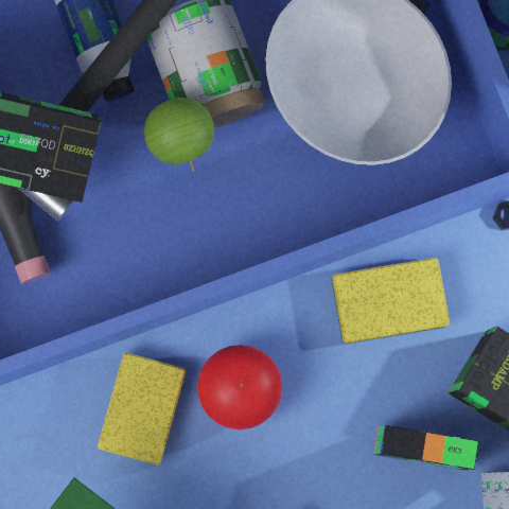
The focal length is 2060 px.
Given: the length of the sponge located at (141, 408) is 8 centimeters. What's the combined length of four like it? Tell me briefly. Going by the figure you gave, it's 32 centimeters.
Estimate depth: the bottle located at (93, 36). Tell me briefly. The bottle located at (93, 36) has a depth from the camera of 169 centimeters.
